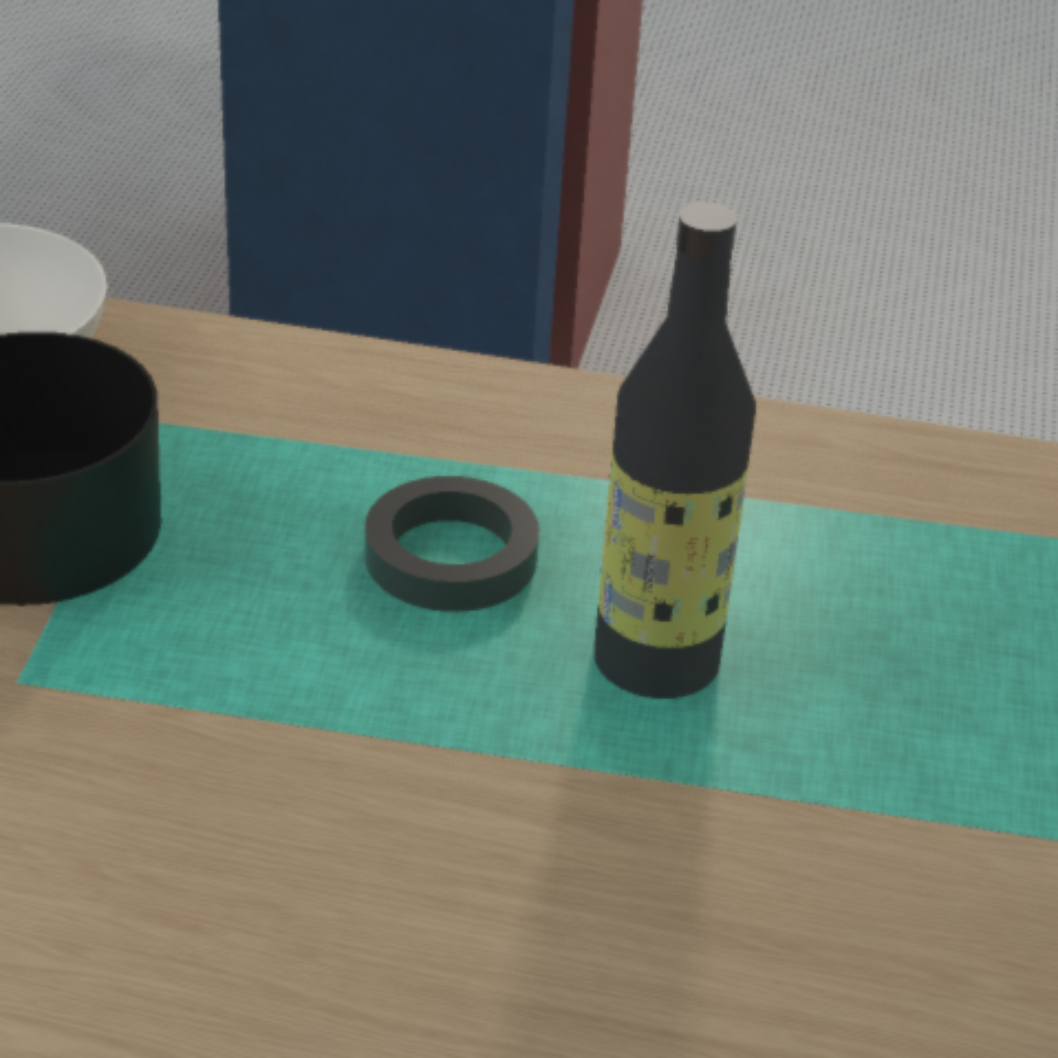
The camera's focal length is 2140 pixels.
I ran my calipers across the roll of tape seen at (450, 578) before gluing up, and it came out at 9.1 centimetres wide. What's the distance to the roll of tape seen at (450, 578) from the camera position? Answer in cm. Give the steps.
Physical size ~ 9.1 cm, as given
Edges: (364, 544), (536, 544)
Size in the image = 536 - 364 = 172 px
Distance = focal length * physical size / size in the image = 2140 * 9.1 / 172 = 113.2 cm
